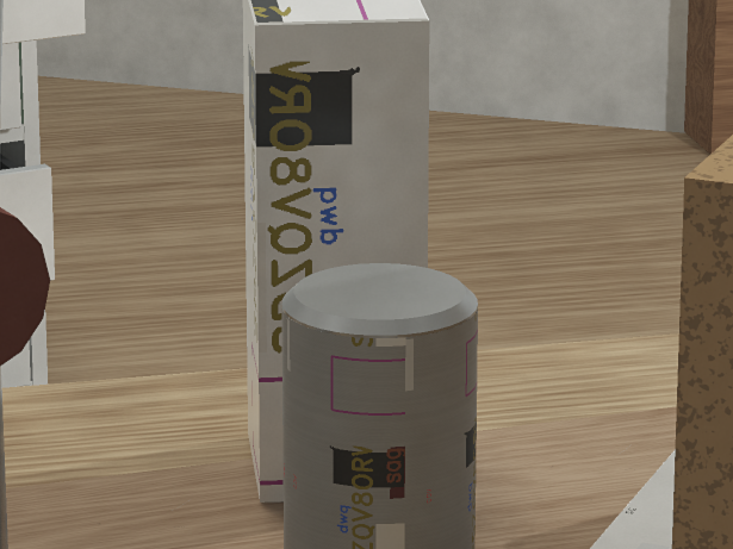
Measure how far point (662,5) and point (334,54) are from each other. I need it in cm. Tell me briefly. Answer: About 274.6 cm, straight-line.
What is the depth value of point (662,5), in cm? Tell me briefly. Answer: Point (662,5) sits about 389.8 cm away.
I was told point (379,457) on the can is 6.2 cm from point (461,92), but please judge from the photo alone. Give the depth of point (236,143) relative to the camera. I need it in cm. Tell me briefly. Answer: It's roughly 389.7 cm from the lens.
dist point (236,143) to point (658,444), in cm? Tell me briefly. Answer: My estimate is 262.2 cm.
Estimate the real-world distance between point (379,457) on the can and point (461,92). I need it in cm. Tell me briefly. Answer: They're about 293.9 cm apart.
